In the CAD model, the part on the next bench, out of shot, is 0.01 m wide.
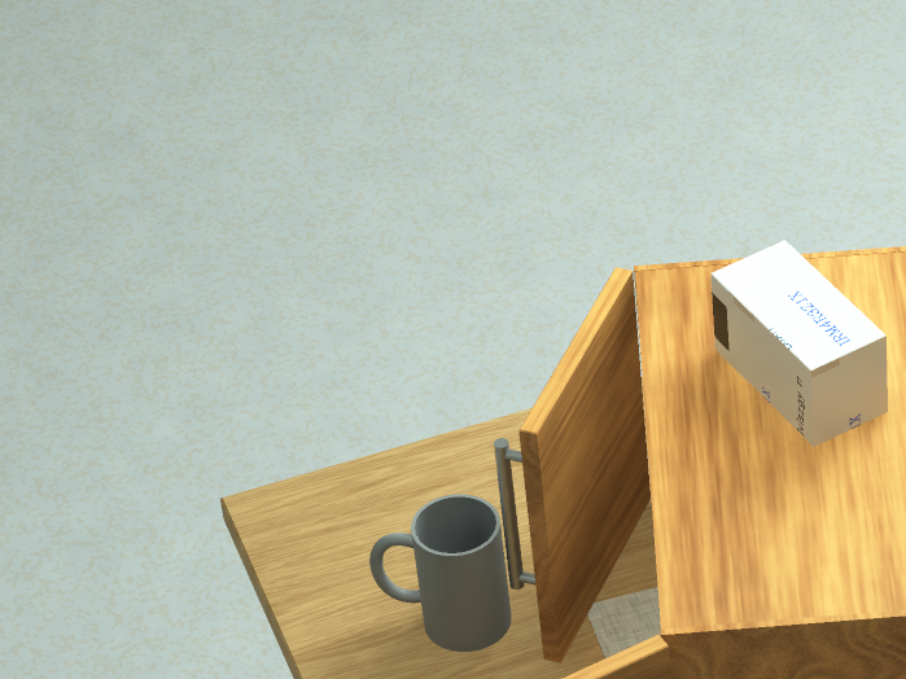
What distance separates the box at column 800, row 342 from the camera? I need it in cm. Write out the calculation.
Real size ≈ 9.4 cm
Edges: (755, 386), (844, 297)
Size in pixels = √((844 - 755)² + (386 - 297)²) = 126 px
Focal length ≈ 3960 px
Depth = focal length × real size / size in pixels = 3960 × 9.4 / 126 = 295.4 cm
